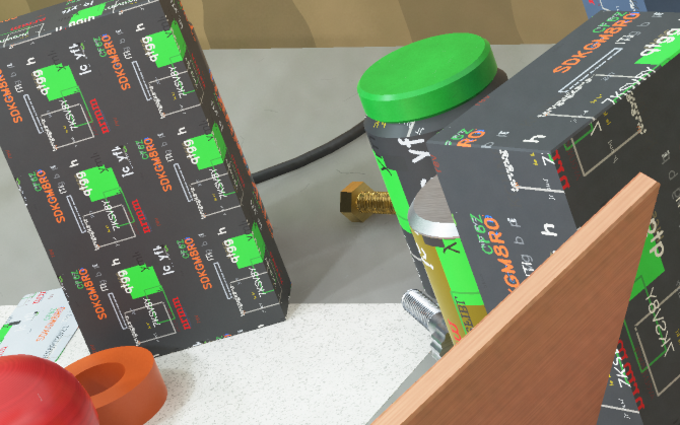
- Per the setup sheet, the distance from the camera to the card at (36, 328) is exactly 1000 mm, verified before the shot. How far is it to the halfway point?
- 500 mm
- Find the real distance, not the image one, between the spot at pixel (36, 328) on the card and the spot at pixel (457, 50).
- around 231 mm
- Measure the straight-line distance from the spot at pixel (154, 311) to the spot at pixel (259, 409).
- around 76 mm
